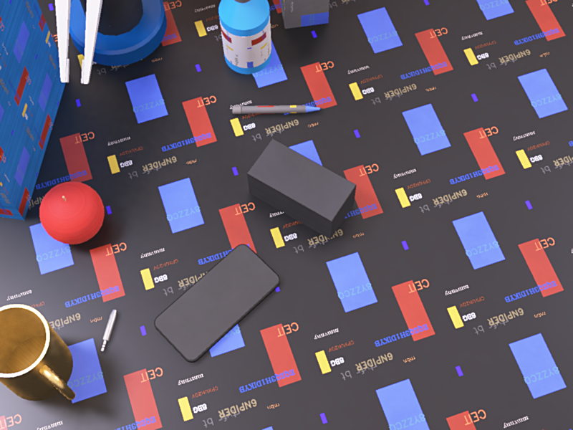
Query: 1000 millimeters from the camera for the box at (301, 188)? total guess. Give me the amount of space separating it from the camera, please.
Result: roughly 1111 millimeters
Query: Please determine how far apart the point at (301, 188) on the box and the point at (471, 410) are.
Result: roughly 334 millimeters
